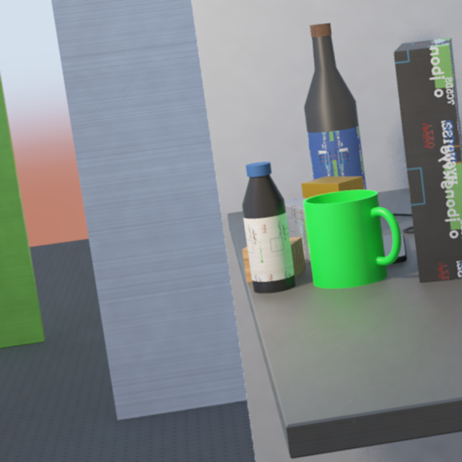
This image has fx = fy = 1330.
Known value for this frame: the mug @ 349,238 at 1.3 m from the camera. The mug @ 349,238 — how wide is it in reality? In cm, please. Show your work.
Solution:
Depth: about 130.0 cm (from the question)
Edges: (309, 244), (400, 232)
Size in the image = sqrt((400 - 309)^2 + (244 - 232)^2) = 92 px
Physical size = depth * size in the image / focal length = 130.0 * 92 / 1330 = 9.0 cm
